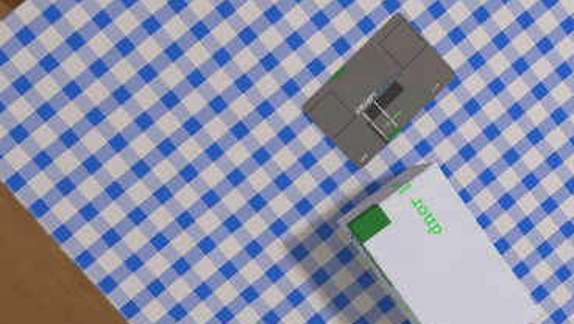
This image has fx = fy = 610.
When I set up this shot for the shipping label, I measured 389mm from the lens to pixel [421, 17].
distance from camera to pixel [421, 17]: 389mm.
